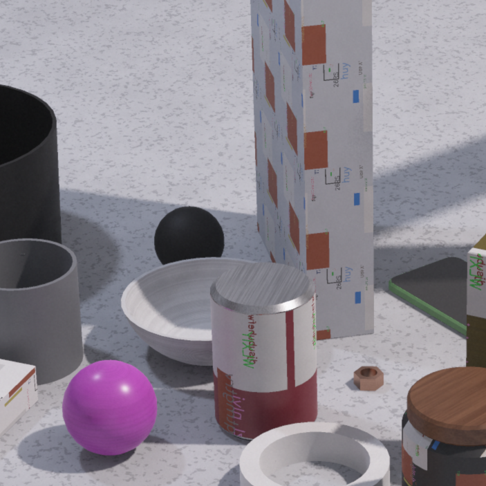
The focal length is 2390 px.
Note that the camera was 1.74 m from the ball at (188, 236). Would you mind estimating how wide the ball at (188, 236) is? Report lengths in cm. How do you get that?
Distance ~ 174.0 cm (given)
Edges: (154, 238), (222, 228)
Size in pixels = sqrt((222 - 154)**2 + (238 - 228)**2) = 69 px
Physical size = distance * size in pixels / focal length = 174.0 * 69 / 2390 = 5.0 cm
